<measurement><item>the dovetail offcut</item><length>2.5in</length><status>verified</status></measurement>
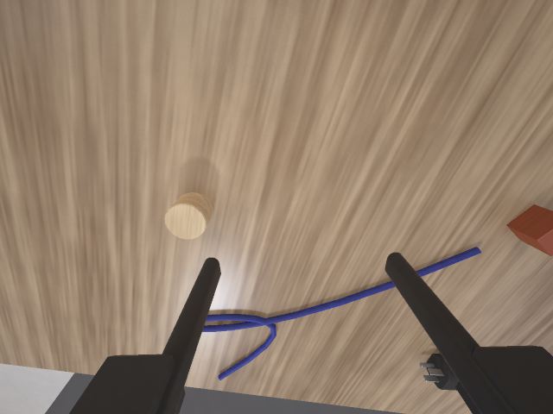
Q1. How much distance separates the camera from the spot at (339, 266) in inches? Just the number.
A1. 8.4

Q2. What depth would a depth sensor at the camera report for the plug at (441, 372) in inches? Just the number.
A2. 10

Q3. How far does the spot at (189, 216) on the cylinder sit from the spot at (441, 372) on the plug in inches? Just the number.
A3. 12.8

